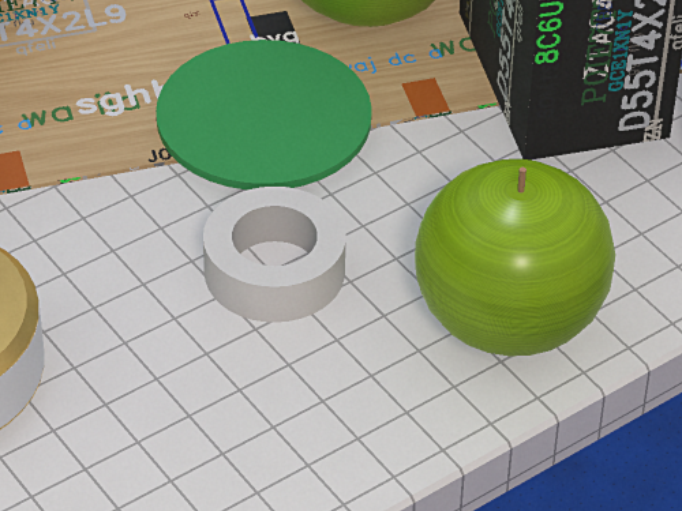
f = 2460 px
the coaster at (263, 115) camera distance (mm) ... 985
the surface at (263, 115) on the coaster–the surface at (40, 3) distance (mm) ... 121
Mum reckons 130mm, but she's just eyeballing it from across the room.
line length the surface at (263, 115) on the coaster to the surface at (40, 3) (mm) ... 121
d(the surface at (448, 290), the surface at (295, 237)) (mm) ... 91
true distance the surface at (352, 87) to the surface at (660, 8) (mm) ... 136
